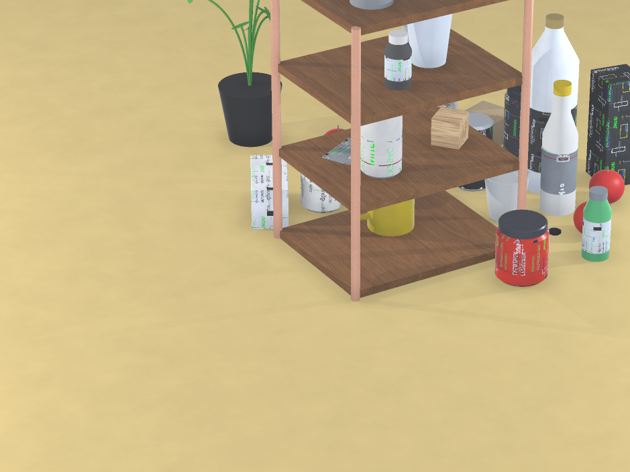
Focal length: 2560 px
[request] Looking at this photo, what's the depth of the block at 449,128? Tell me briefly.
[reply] Looks like 4.14 metres.
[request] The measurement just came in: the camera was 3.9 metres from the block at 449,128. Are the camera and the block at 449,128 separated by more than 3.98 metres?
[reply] no
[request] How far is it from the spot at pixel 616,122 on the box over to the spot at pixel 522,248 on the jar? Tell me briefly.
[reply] Straight line: 0.38 metres.
